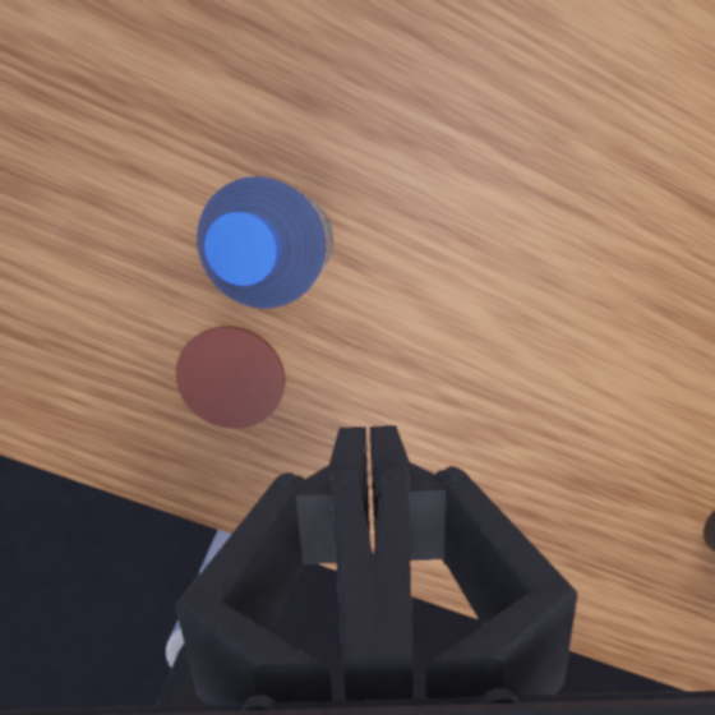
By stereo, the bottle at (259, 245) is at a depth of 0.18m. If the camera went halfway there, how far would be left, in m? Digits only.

0.09

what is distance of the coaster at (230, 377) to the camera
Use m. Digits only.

0.34

